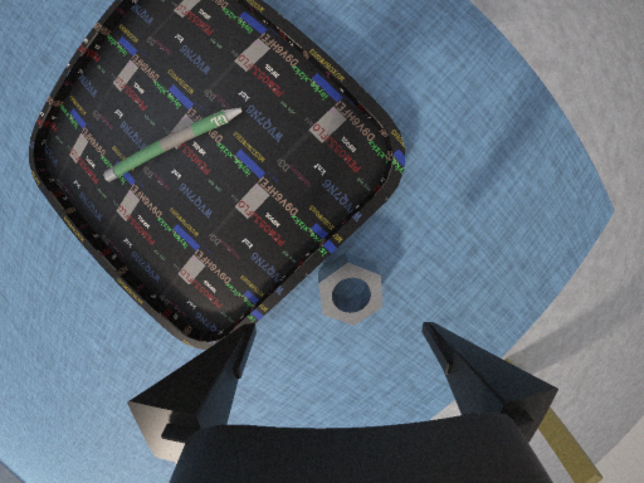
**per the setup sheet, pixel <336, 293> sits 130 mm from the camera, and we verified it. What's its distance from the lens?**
130 mm

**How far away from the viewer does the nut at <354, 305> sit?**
124 mm

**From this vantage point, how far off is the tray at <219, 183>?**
114 mm

